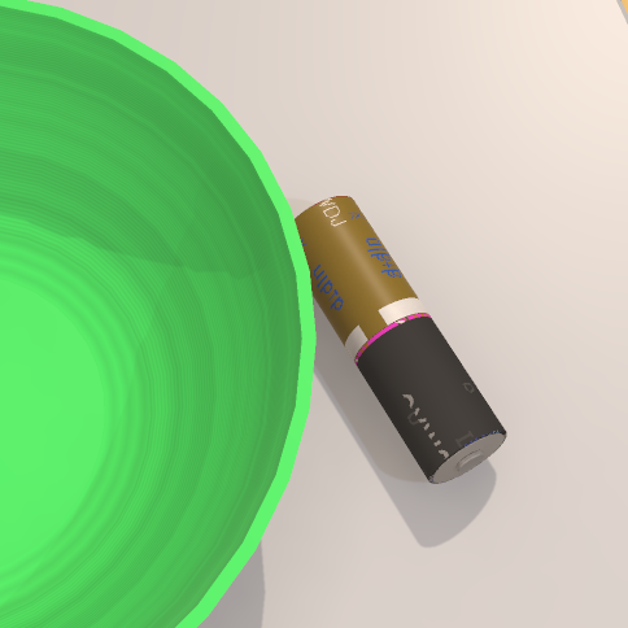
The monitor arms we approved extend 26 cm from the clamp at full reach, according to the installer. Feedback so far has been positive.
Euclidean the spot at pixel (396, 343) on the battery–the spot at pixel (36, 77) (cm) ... 11
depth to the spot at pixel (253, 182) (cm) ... 38
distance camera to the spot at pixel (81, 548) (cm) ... 39
